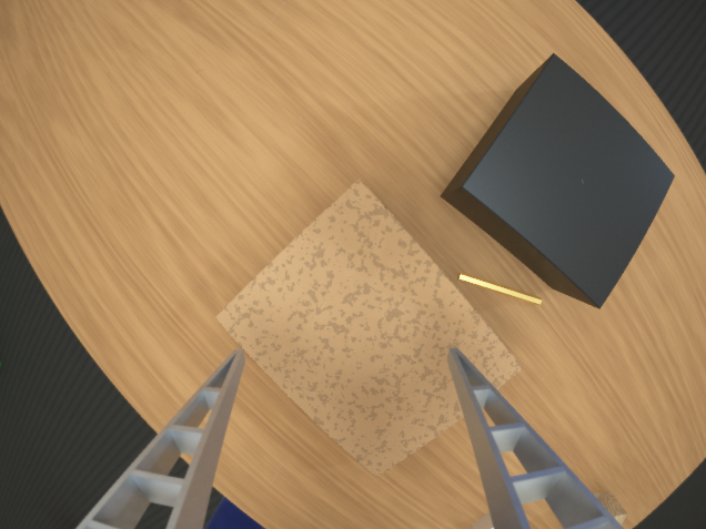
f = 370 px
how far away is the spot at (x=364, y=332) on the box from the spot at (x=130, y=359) 21.2 centimetres
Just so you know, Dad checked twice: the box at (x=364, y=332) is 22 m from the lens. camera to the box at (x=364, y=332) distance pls I think there's been a mix-up: it looks like 22.2 centimetres, not 22 m.
